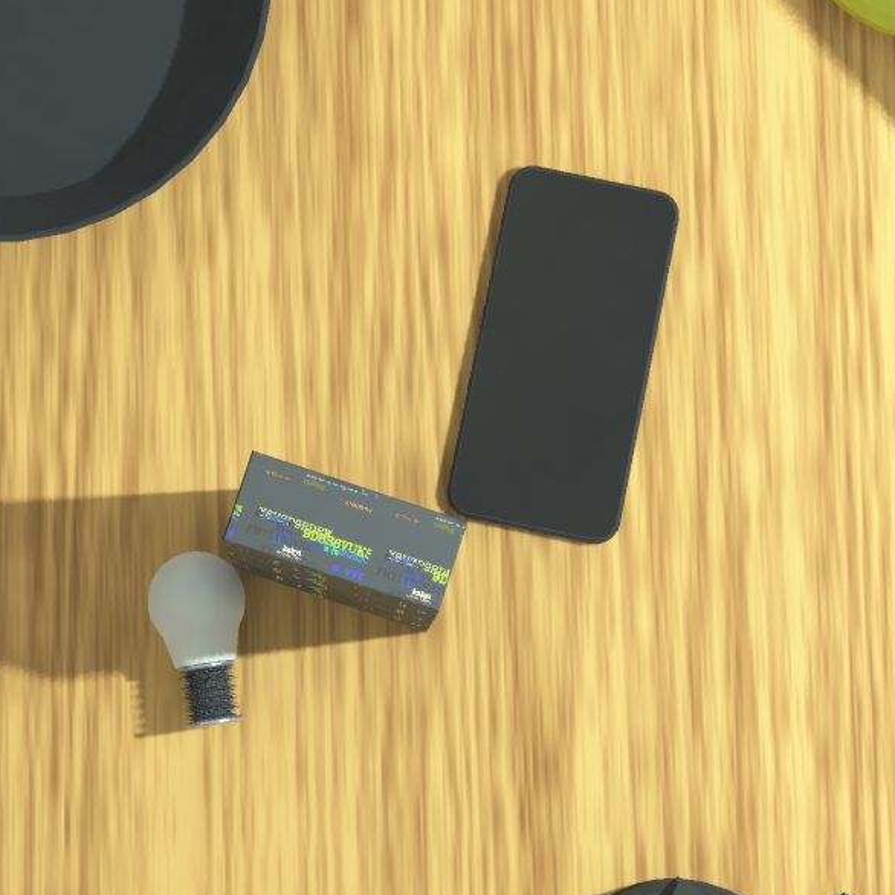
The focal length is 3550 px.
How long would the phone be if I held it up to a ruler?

approximately 16 cm

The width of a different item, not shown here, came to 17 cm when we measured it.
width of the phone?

approximately 8 cm

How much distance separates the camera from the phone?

approximately 155 cm

